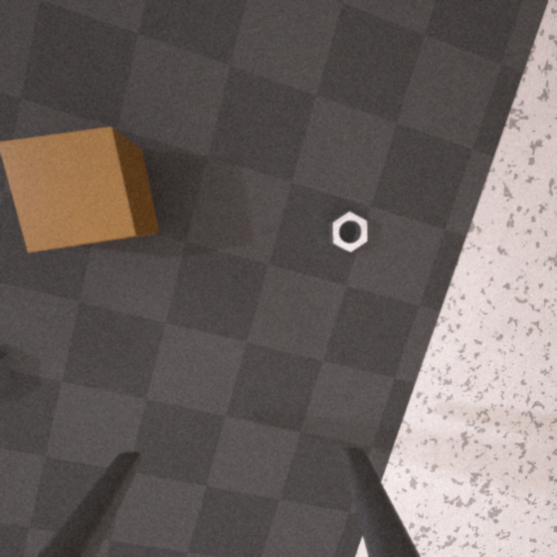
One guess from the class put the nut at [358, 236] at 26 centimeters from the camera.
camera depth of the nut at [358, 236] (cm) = 13.8
